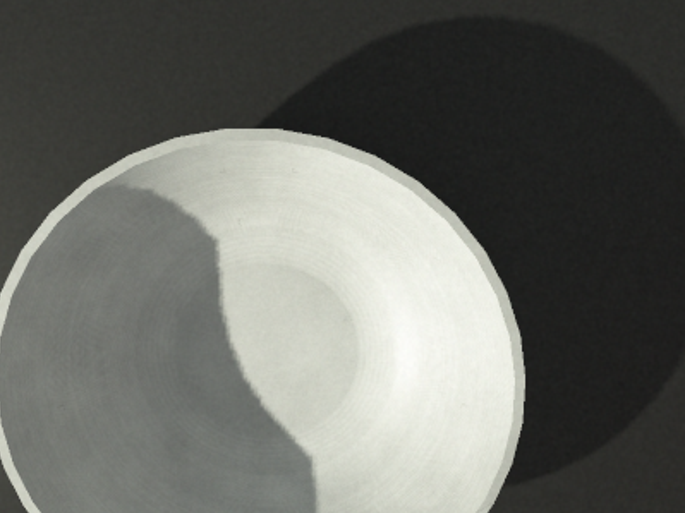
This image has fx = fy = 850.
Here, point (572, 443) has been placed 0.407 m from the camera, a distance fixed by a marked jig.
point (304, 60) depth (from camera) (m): 0.368
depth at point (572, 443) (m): 0.407
